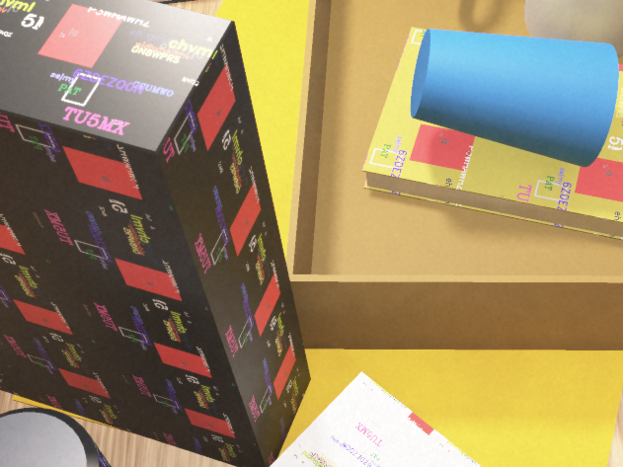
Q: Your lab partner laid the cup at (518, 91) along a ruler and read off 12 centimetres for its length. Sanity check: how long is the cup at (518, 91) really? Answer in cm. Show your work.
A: Real span = 12.0 cm, as given
Answer: 12.0 cm
